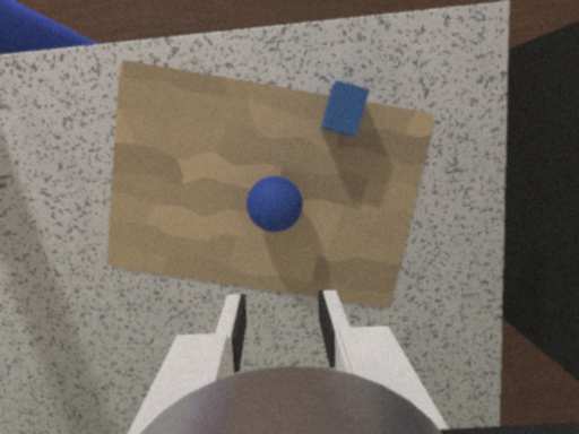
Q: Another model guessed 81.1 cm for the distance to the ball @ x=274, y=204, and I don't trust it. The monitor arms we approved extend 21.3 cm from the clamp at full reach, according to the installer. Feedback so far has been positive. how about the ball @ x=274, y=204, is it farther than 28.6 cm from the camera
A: yes
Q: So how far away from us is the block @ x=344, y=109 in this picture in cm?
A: 40.2
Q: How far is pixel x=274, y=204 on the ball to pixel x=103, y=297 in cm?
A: 28.2
